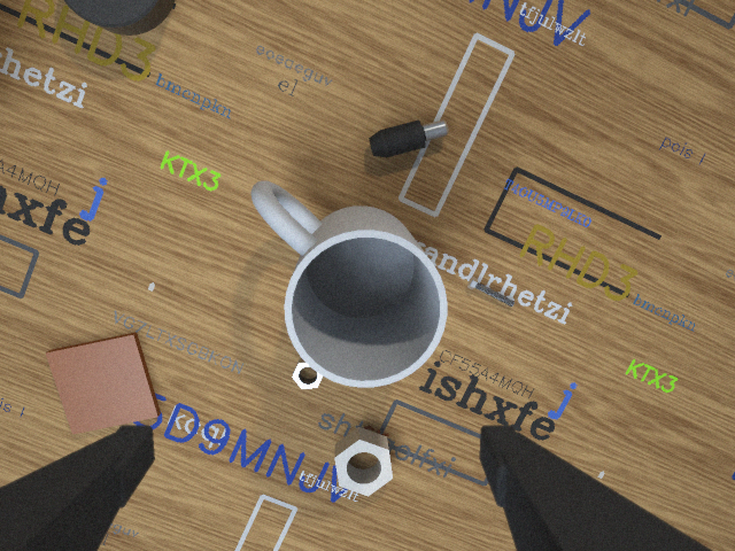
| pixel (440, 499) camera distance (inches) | 15.3 |
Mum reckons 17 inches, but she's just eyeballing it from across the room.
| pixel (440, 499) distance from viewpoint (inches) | 15.3 |
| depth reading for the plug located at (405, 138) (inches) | 12.8 |
